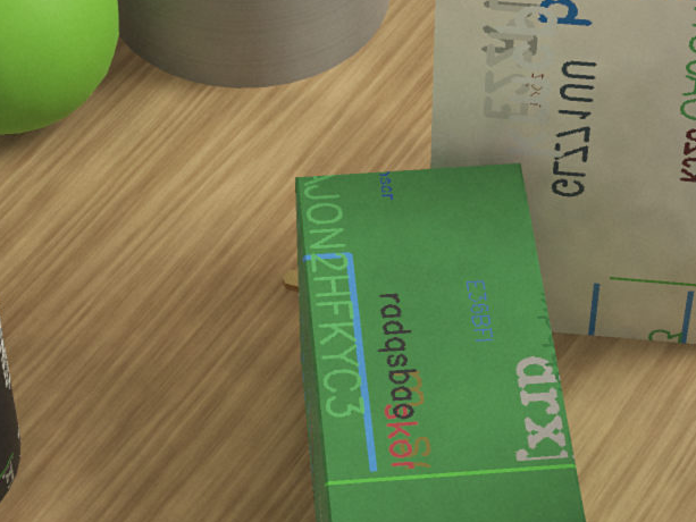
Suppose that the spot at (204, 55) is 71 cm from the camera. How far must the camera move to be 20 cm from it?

51 cm

